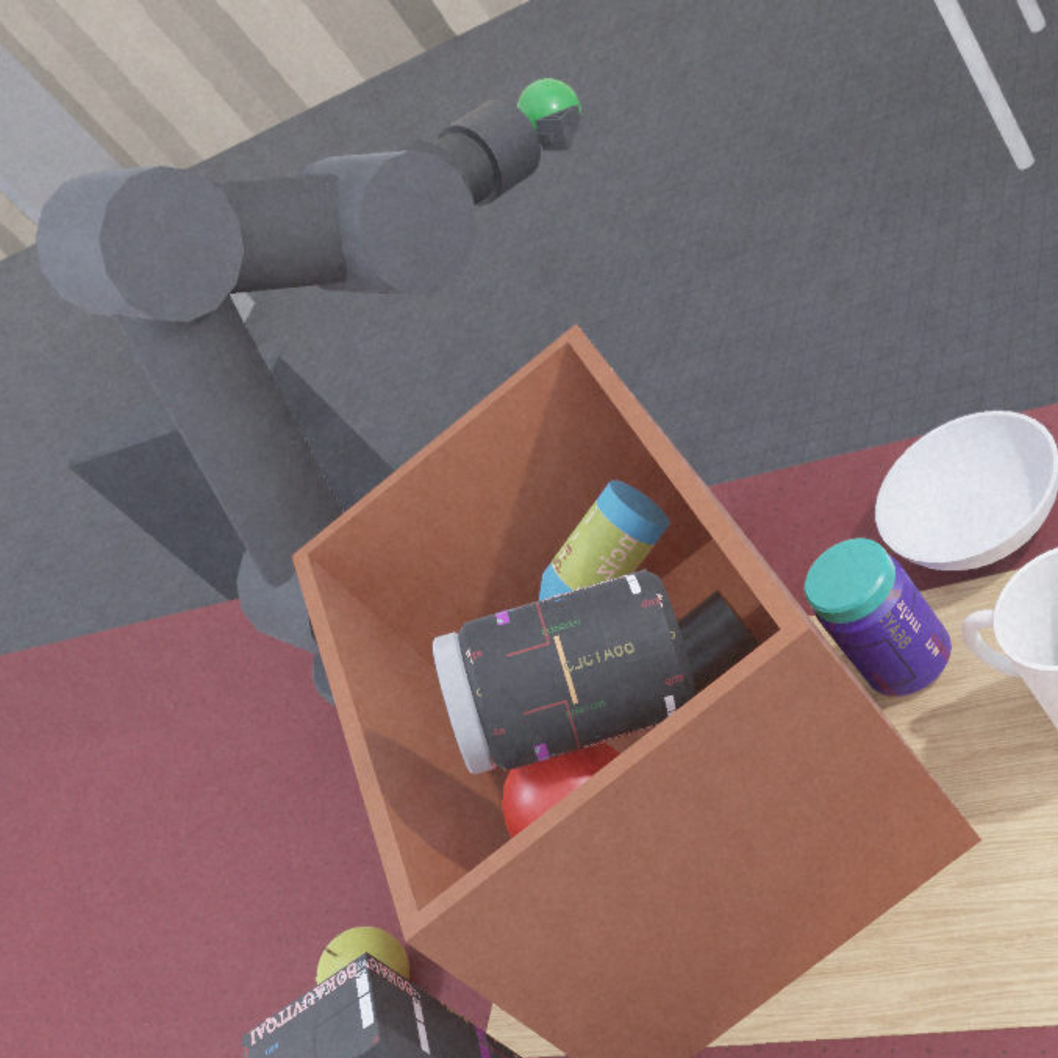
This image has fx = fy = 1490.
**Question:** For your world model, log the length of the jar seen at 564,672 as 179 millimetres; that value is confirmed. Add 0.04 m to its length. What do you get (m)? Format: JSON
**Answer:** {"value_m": 0.219}

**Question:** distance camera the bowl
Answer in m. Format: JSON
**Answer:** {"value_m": 1.412}

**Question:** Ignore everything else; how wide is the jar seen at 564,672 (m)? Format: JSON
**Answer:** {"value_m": 0.113}

